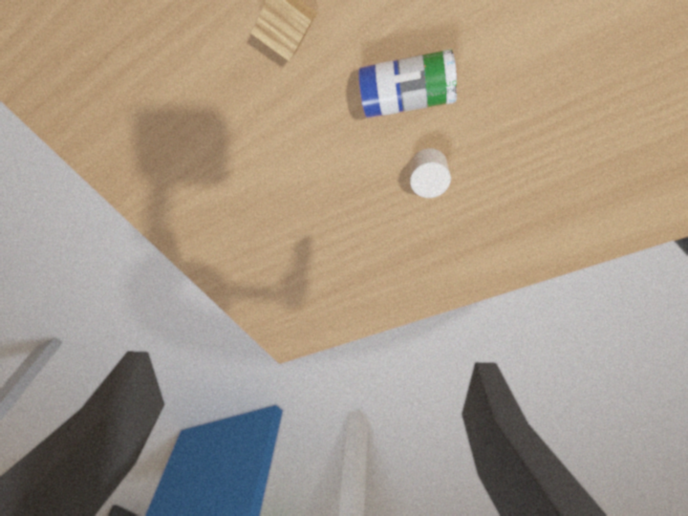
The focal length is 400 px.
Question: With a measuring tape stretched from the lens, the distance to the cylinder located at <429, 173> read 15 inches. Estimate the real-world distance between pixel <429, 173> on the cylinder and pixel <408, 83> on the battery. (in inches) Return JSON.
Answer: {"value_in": 3.4}

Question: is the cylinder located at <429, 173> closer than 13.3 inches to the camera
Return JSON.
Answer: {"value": false}

